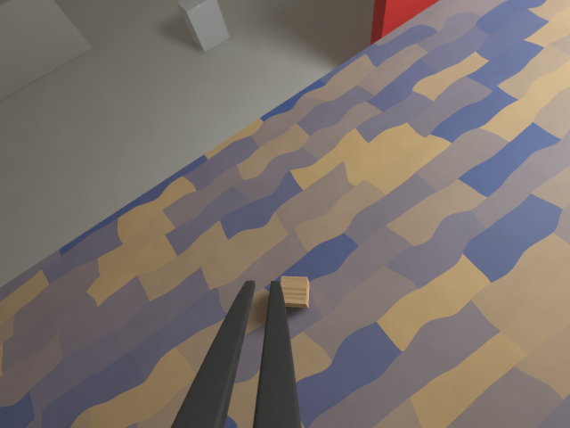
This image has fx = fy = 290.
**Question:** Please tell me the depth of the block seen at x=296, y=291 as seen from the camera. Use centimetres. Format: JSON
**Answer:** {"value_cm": 24.3}

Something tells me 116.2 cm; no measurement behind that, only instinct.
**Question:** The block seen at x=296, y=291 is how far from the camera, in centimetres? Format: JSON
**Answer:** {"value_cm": 24.3}

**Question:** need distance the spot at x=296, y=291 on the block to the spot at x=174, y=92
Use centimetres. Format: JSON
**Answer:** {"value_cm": 160.6}

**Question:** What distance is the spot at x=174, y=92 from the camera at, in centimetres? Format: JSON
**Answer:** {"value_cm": 154.6}

